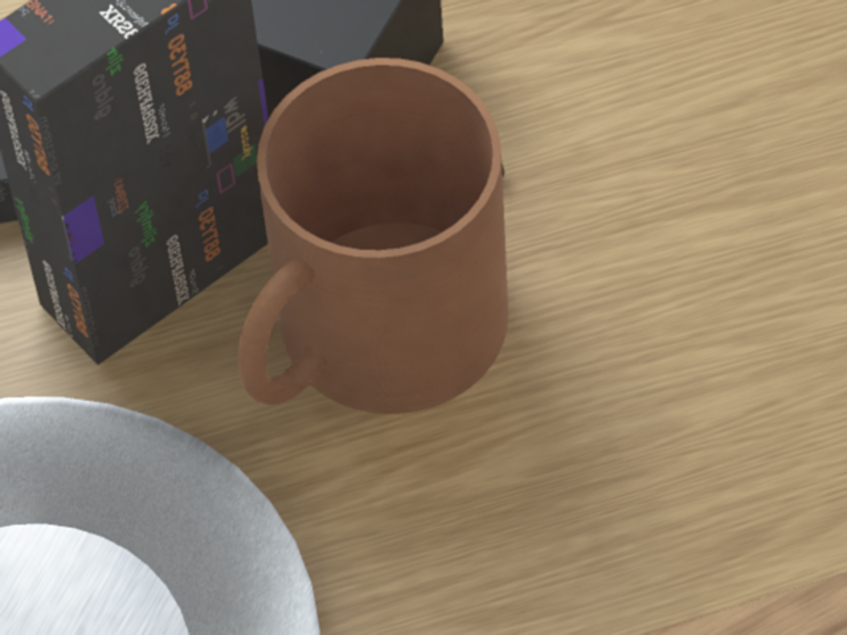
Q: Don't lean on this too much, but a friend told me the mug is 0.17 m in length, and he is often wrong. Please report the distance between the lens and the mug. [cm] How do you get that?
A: True span ≈ 13.5 cm
Opposite edges: (367, 411), (396, 59)
Span in the image = sqrt((396 - 367)^2 + (411 - 59)^2) = 353 px
Focal length ≈ 3440 px
Distance = focal length * true span / span in the image = 3440 * 13.5 / 353 = 131.6 cm
